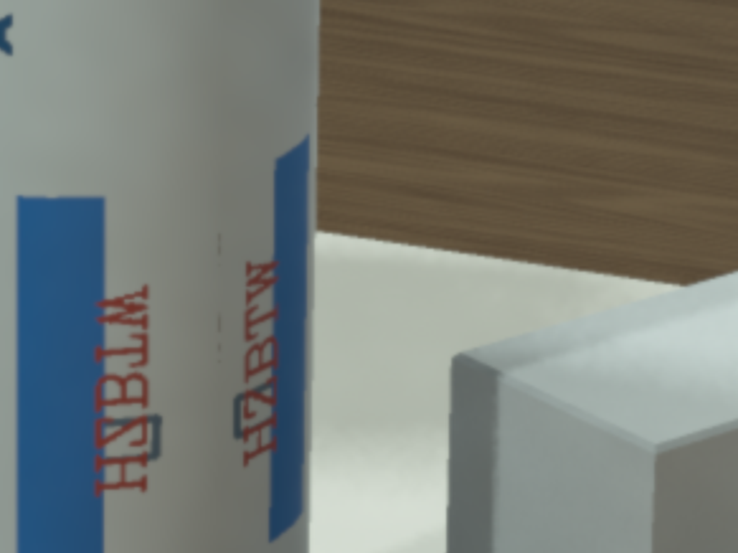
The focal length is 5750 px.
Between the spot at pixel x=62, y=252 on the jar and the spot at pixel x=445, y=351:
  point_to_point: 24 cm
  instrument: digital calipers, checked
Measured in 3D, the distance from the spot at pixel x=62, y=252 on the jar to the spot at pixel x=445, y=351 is 24 cm.
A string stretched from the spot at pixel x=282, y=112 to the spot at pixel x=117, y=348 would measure 4 cm.
